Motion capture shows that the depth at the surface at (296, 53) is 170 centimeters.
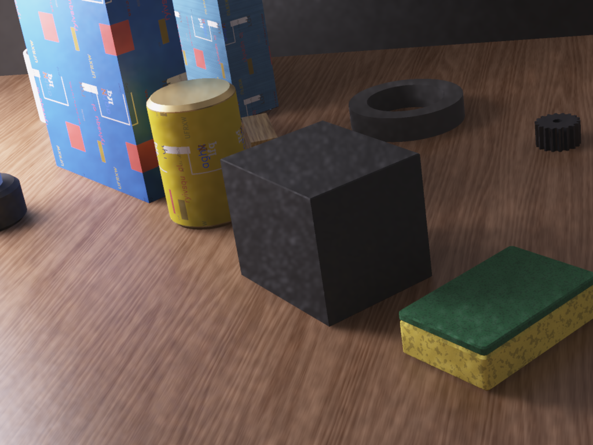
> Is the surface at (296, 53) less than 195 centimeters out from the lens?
yes
